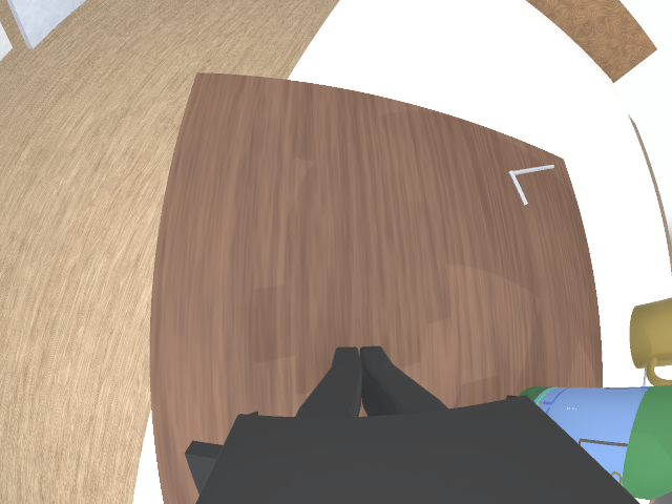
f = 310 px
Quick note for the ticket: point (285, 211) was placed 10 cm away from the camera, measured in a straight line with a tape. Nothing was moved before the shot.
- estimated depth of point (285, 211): 10 cm
